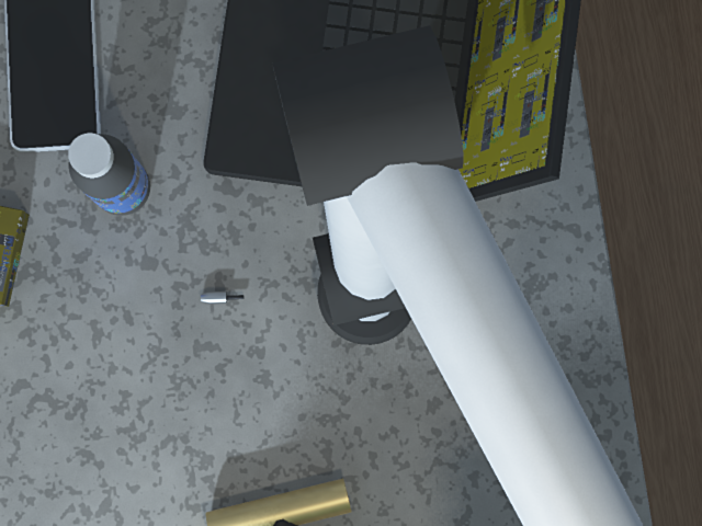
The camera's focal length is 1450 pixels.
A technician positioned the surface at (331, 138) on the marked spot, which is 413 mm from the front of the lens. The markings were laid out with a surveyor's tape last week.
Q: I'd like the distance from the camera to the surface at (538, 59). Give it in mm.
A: Depth: 753 mm.
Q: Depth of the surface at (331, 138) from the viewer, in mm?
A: It's 413 mm away.
